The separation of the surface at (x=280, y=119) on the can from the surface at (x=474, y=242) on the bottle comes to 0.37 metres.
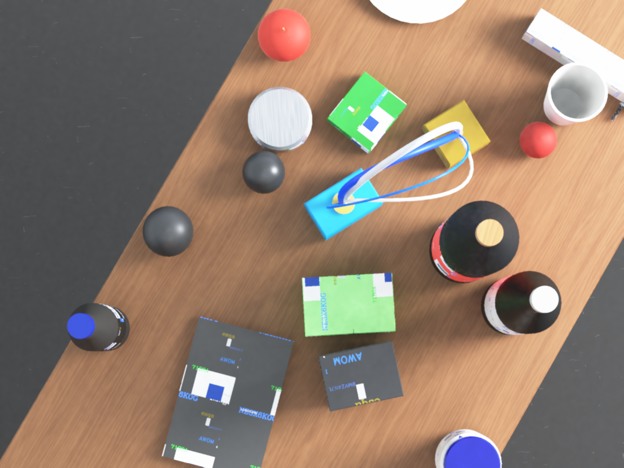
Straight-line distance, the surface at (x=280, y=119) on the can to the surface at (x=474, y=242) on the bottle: 0.37 metres.
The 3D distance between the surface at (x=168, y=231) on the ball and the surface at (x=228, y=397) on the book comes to 0.23 metres.
